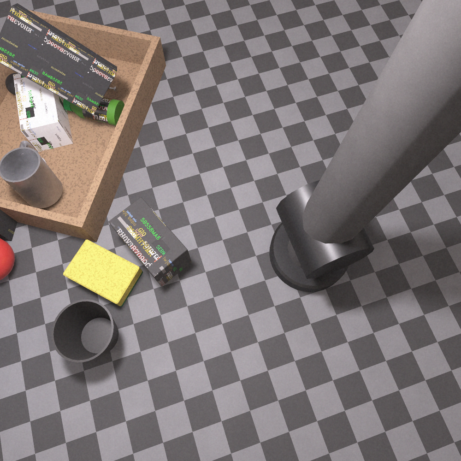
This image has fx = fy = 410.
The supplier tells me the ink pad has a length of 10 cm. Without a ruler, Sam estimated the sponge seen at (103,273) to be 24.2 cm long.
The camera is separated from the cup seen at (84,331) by 65.6 cm.
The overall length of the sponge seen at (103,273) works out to 11 cm.
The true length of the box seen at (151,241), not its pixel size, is 13.4 cm.
